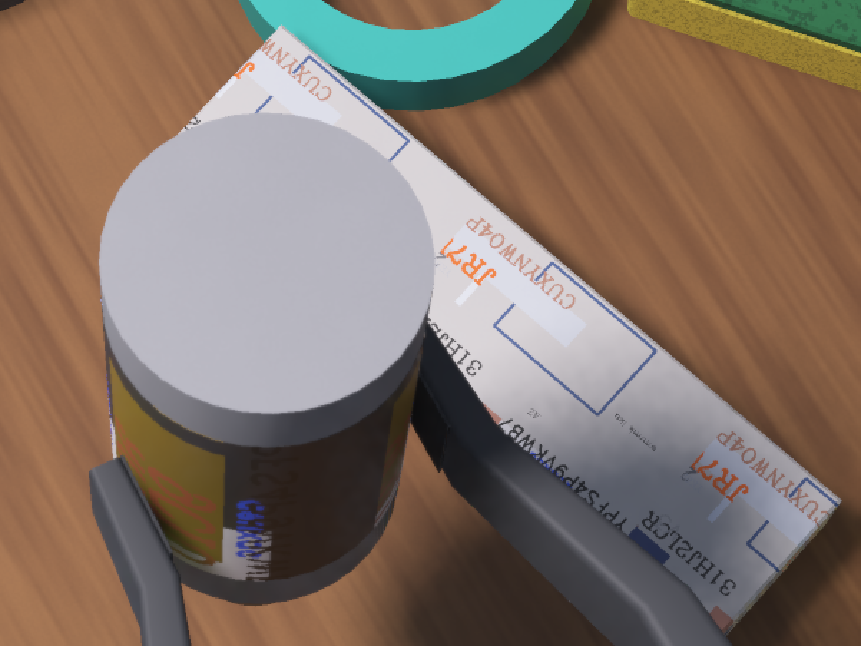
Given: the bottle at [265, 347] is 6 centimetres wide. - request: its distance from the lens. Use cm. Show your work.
Actual size = 6.0 cm (your figure)
Opposite edges: (106, 368), (421, 349)
Size in the image = √((421 − 106)² + (368 − 349)²) = 316 px
Focal length ≈ 2800 px
Depth = focal length × actual size ÷ size in the image = 2800 × 6.0 ÷ 316 = 53.2 cm
